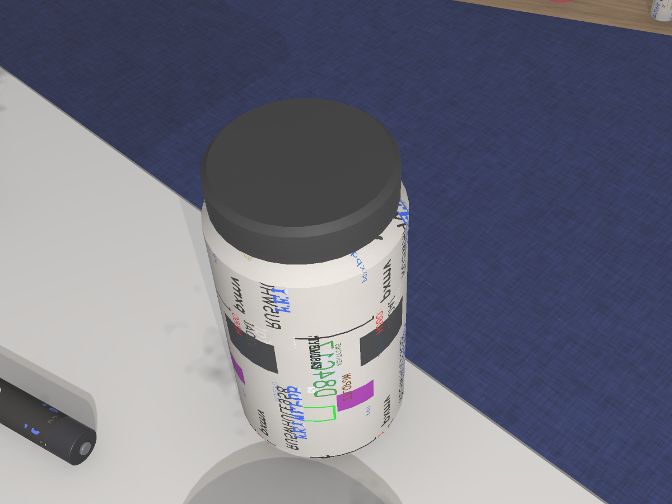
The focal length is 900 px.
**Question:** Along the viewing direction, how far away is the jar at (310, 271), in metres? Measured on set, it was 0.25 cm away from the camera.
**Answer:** About 0.25 meters, going by the photo. Is 0.25 cm a typo?

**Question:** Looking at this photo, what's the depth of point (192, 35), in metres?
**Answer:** It's about 2.011 meters away.

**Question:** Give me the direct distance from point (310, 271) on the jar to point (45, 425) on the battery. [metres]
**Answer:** 0.137 meters

